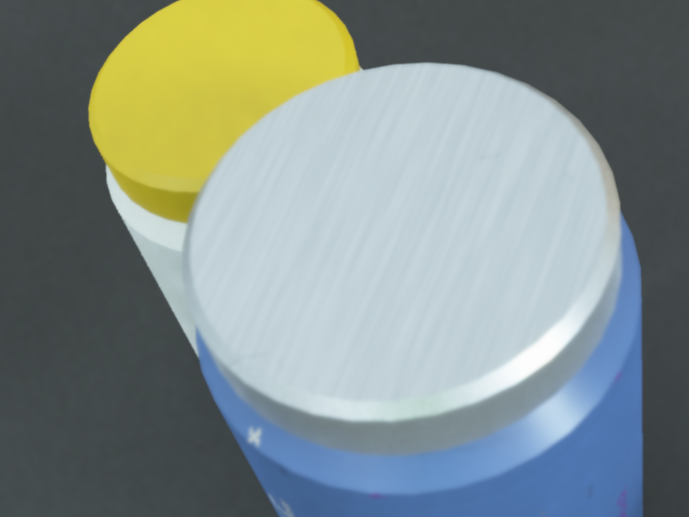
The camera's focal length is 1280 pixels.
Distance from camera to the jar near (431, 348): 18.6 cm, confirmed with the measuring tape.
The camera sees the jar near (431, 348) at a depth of 18.6 cm.
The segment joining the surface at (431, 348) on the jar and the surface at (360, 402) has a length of 1.3 cm.
